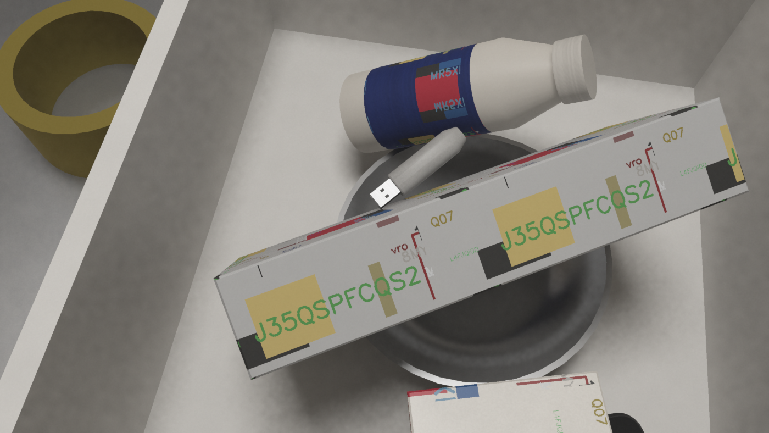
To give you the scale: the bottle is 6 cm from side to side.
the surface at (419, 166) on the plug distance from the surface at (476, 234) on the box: 10 cm.
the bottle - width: 6 cm.
